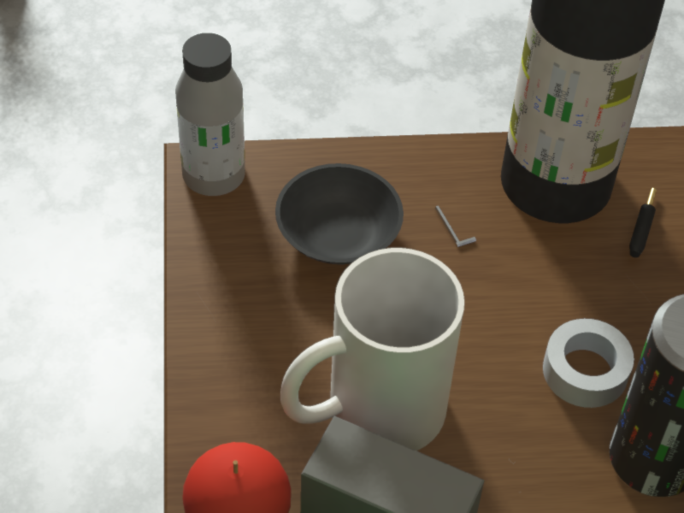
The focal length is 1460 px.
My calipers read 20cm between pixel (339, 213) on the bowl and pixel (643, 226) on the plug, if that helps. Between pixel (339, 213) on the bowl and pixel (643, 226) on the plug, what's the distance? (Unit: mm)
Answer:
200 mm
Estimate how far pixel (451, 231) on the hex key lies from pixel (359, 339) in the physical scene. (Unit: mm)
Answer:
203 mm
